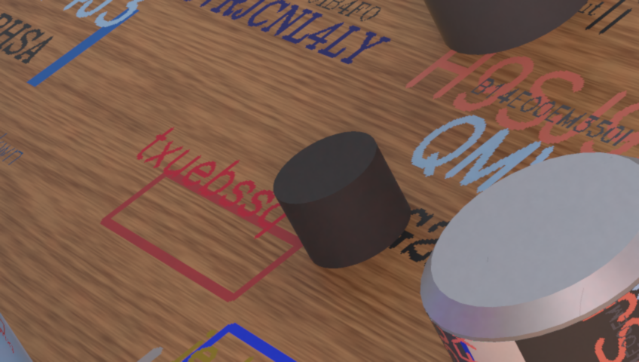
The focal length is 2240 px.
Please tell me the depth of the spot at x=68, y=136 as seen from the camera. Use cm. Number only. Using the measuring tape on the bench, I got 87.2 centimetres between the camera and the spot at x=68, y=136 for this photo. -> 87.2
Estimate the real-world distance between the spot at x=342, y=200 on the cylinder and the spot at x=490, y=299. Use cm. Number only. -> 28.2
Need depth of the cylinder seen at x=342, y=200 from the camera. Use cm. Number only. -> 69.2
